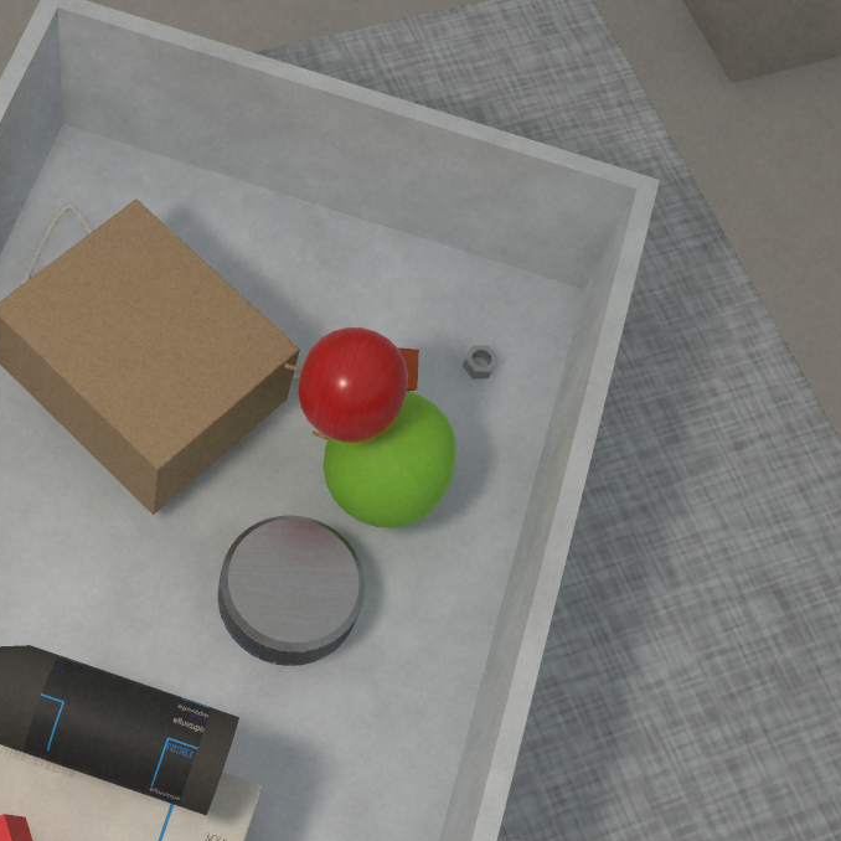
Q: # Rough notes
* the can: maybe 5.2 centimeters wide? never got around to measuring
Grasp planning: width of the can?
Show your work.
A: Distance ≈ 89.6 cm
Opposite edges: (220, 570), (359, 610)
Span in pixels = sqrt((359 - 220)^2 + (610 - 570)^2) = 145 px
Focal length ≈ 1540 px
True span = distance * span in pixels / focal length = 89.6 * 145 / 1540 = 8.4 cm
